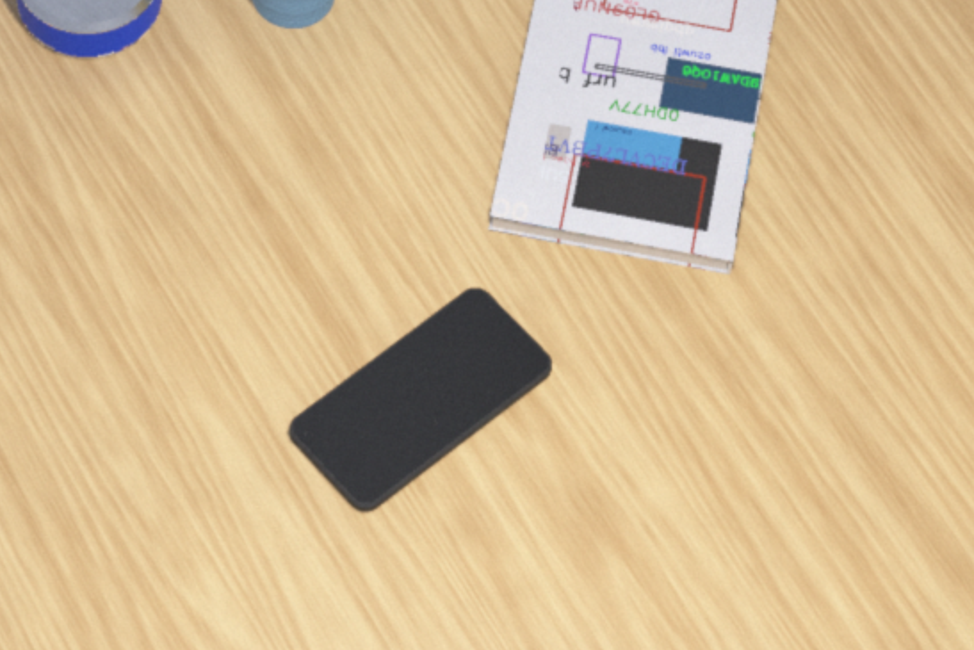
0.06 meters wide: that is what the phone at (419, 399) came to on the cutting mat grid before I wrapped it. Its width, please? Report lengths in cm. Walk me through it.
Real size ≈ 6.0 cm (your figure)
Answer: 6.0 cm
